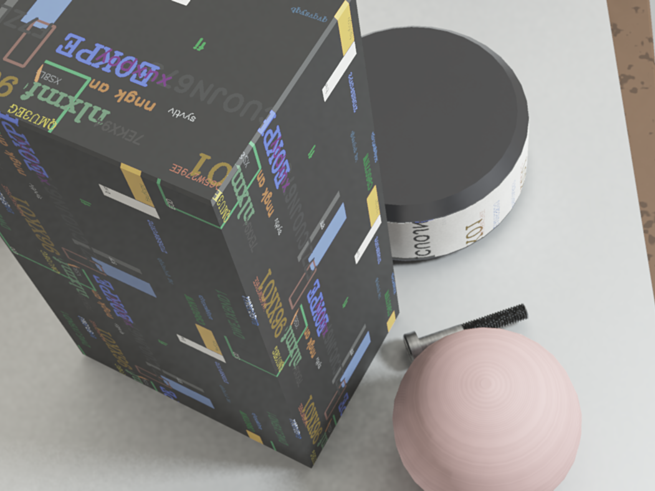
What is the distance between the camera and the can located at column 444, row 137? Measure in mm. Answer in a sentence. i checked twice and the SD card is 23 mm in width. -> Along the camera's viewing axis, the can located at column 444, row 137 is 404 mm out.
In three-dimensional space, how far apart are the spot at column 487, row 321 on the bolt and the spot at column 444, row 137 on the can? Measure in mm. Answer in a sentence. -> The direct distance between the spot at column 487, row 321 on the bolt and the spot at column 444, row 137 on the can works out to 65 mm.
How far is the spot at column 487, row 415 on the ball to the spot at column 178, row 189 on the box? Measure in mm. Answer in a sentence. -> The distance from the spot at column 487, row 415 on the ball to the spot at column 178, row 189 on the box is 127 mm.
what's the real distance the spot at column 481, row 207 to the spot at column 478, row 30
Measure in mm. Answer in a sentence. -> Measured point to point, the spot at column 481, row 207 and the spot at column 478, row 30 are 102 mm apart.
